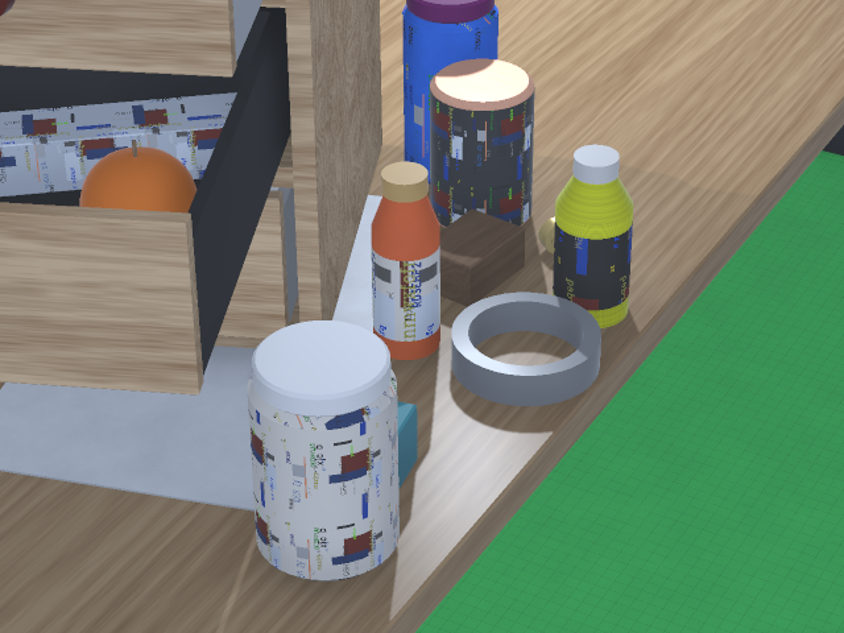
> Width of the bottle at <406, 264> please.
0.04 meters
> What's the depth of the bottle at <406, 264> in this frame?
1.42 meters
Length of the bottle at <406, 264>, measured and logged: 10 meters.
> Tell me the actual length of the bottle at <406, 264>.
I think there's been a mix-up: it looks like 0.13 meters, not 10 meters.
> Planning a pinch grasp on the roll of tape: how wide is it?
0.1 meters
